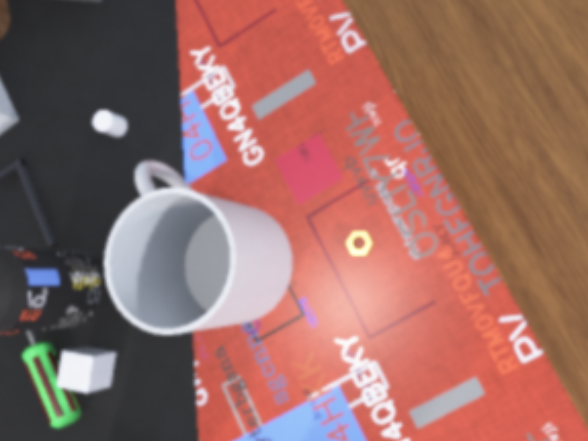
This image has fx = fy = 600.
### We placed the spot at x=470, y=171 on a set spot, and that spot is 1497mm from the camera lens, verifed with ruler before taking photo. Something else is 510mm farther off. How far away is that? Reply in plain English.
That comes to 2007mm.

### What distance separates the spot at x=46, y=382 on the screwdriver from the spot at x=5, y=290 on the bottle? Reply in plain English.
The 3D distance between the spot at x=46, y=382 on the screwdriver and the spot at x=5, y=290 on the bottle comes to 155mm.

